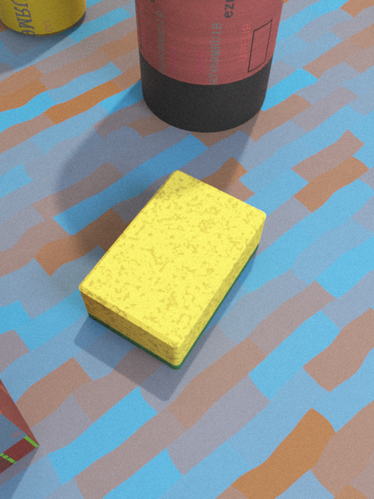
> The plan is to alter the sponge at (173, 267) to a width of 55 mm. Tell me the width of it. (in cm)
6.3 cm
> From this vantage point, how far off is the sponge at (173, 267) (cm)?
24.4 cm
